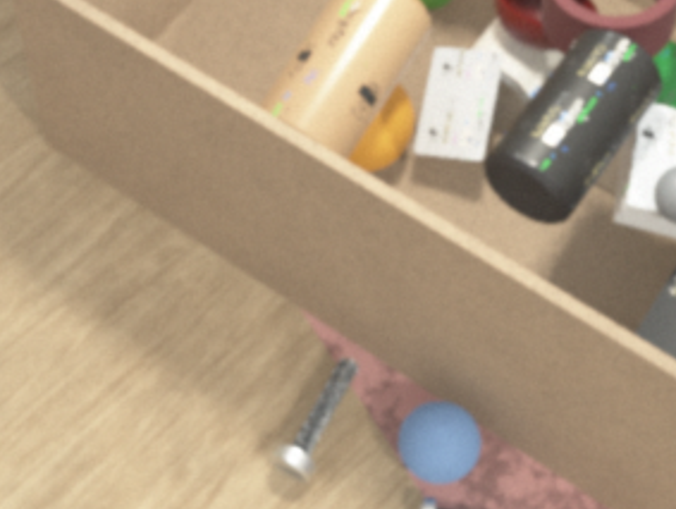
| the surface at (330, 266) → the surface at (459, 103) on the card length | 18.8 centimeters. |
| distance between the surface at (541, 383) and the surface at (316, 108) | 24 centimeters. |
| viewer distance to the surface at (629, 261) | 119.9 centimeters. |
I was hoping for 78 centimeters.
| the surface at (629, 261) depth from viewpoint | 119.9 centimeters. |
